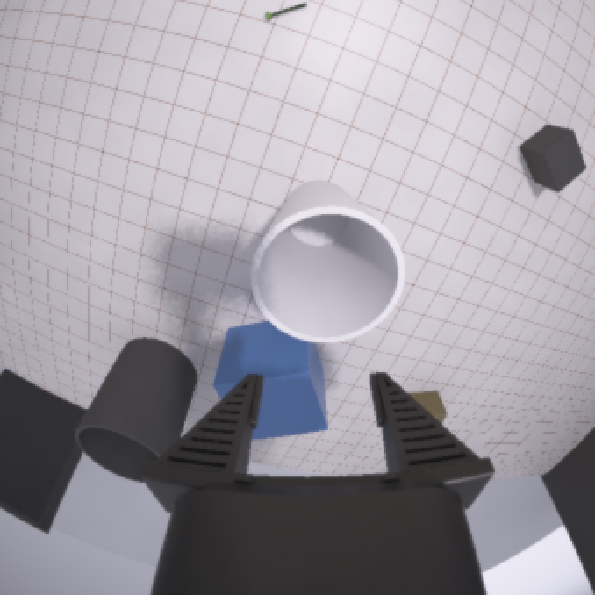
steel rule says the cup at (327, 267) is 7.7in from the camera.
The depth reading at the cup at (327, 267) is 7.7in.
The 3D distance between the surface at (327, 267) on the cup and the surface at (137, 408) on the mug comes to 5.9in.
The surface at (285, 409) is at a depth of 8.5in.
